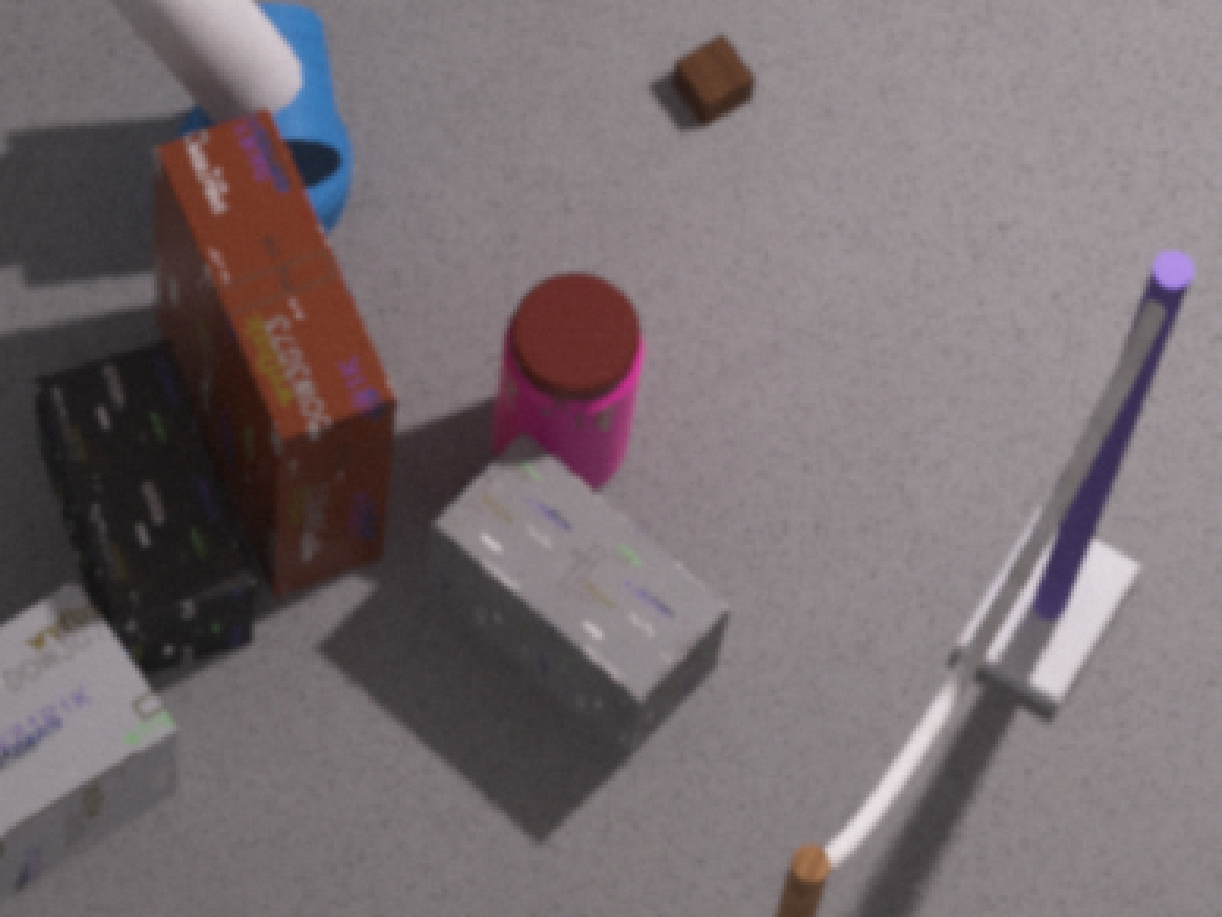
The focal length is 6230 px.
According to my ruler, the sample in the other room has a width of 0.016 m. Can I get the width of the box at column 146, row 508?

0.07 m

